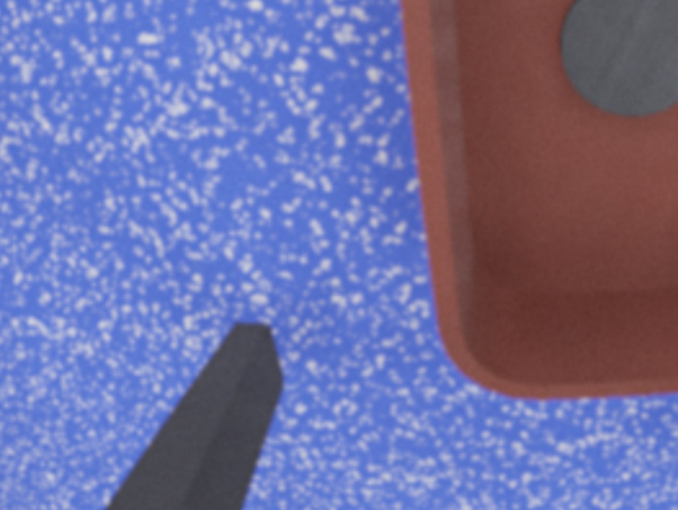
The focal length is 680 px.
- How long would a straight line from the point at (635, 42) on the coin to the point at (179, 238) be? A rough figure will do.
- roughly 10 cm
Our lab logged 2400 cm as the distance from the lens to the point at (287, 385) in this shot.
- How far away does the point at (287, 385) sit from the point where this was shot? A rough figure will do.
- That 2400 cm doesn't fit this picture. I'd estimate 15 cm.
